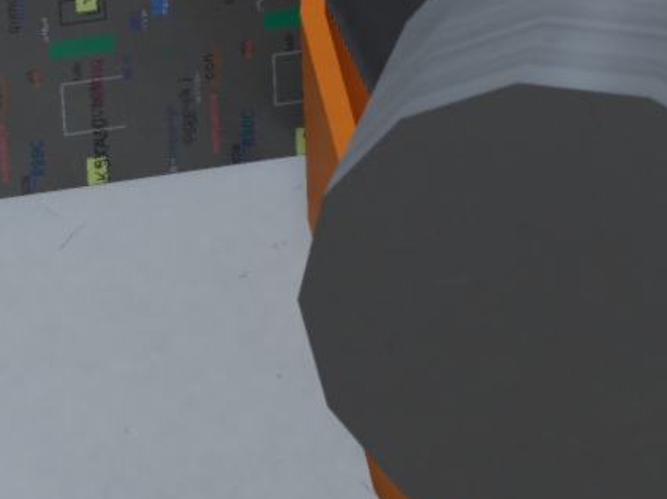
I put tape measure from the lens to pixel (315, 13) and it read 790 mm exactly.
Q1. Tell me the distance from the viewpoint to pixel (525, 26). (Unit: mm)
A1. The camera is 336 mm from pixel (525, 26).

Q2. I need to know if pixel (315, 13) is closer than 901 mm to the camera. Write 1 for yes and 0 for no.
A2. 1

